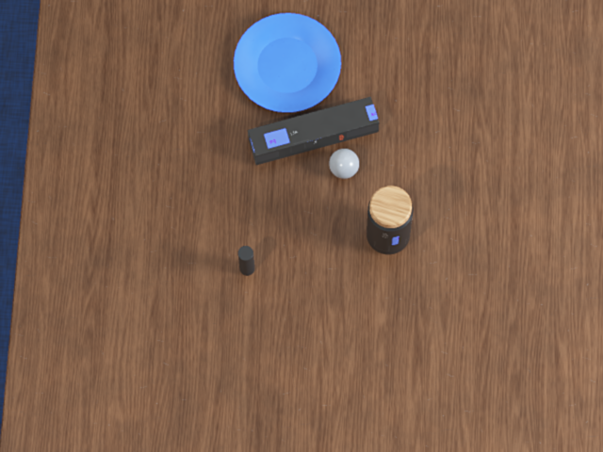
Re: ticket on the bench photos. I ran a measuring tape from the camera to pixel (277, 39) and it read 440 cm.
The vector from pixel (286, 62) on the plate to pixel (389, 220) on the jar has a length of 47 cm.
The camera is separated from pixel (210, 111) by 436 cm.
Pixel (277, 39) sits 440 cm from the camera.
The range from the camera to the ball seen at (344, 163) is 426 cm.
